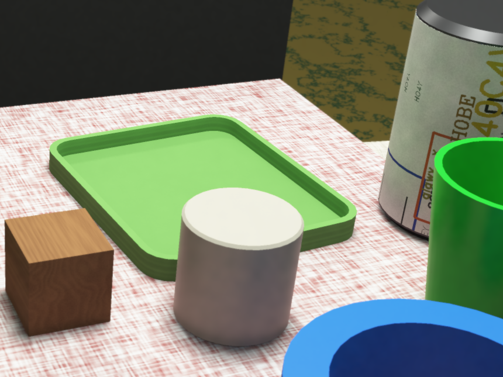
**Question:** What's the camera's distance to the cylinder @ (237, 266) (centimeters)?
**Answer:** 39.7 cm

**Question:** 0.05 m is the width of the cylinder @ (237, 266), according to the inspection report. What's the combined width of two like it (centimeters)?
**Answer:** 10 cm

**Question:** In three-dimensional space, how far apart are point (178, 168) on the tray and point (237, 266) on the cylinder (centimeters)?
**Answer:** 16.6 cm

